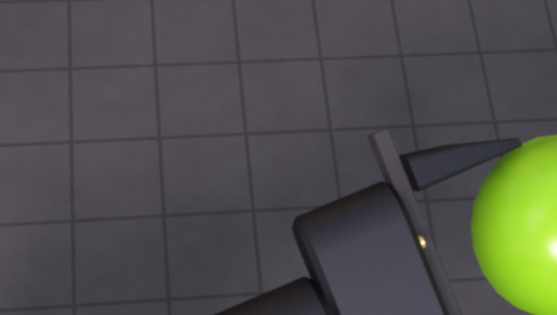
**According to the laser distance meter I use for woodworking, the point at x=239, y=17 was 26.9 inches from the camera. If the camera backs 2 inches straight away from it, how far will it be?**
That comes to 28.9 inches.

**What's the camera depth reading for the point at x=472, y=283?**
The camera is 24 inches from the point at x=472, y=283.

